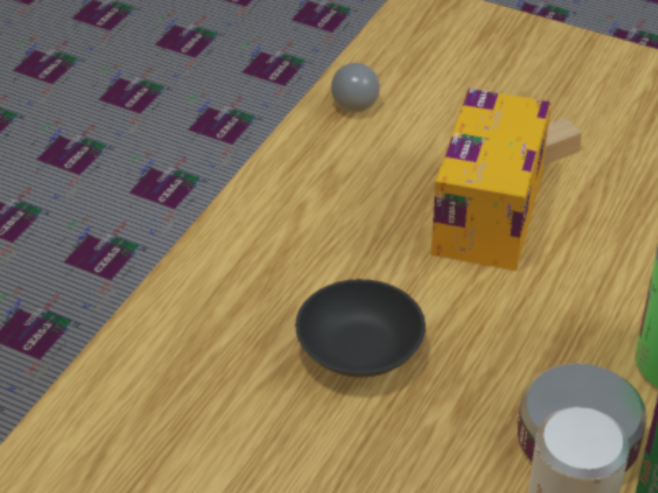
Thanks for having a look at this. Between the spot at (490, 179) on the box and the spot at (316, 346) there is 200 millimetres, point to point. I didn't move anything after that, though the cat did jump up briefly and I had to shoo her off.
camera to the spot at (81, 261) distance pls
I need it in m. 2.225 metres
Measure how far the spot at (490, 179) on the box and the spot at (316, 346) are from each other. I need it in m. 0.2 metres
